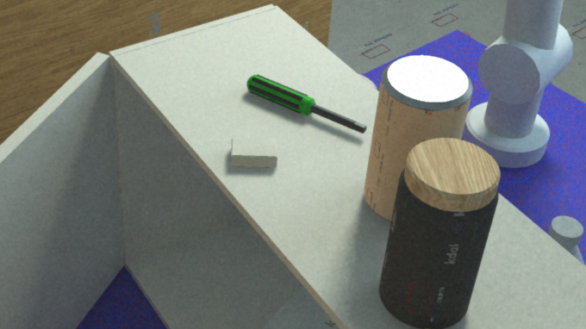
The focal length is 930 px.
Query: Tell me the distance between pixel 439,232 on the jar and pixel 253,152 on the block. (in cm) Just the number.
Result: 22.7
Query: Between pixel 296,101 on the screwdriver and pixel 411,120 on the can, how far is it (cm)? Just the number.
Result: 18.3
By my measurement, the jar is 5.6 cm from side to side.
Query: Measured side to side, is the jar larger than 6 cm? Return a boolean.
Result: false
